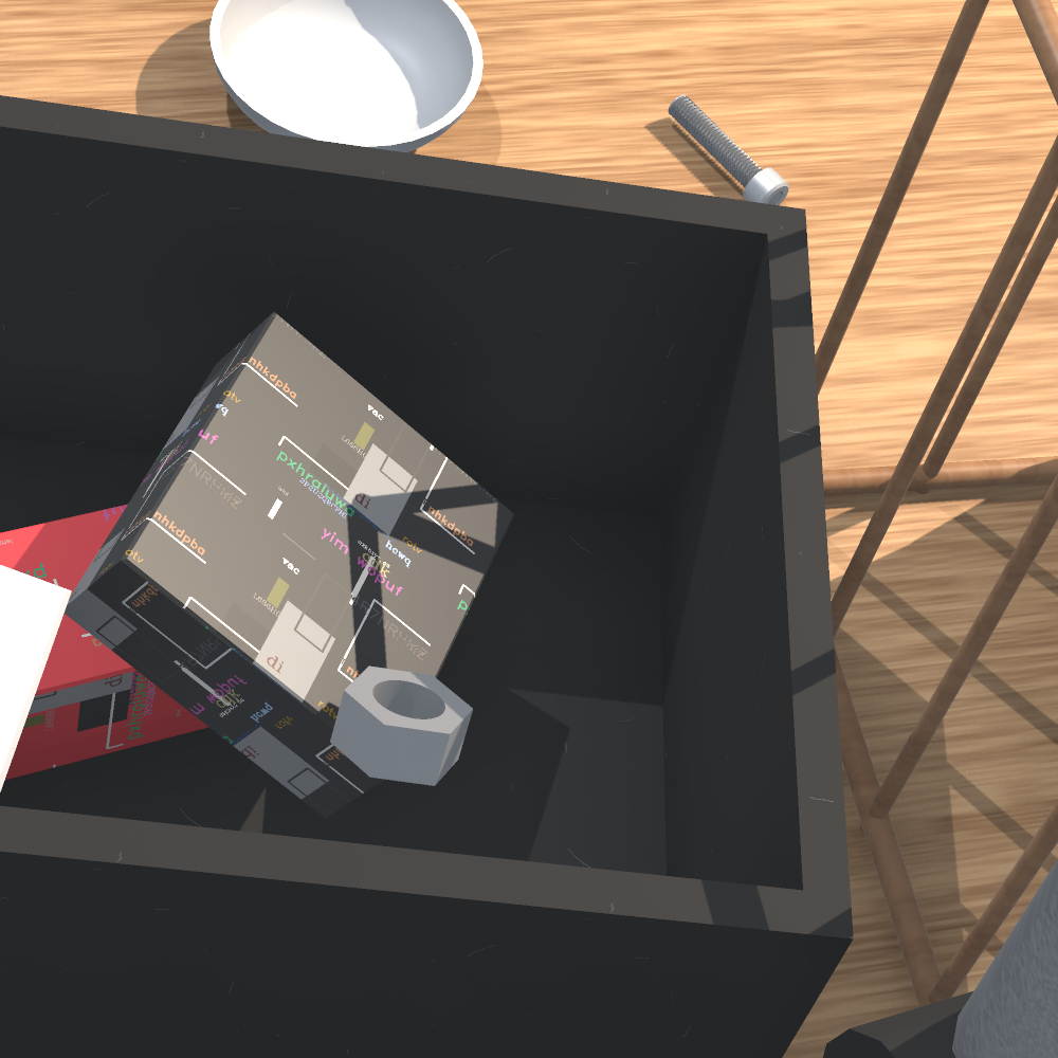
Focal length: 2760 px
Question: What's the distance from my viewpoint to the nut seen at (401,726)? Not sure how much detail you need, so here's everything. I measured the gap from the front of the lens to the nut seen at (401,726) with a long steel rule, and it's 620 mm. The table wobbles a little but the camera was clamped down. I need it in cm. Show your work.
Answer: Distance = 62.0 cm (from the question)
No estimate is needed, so the answer is 62.0 cm.
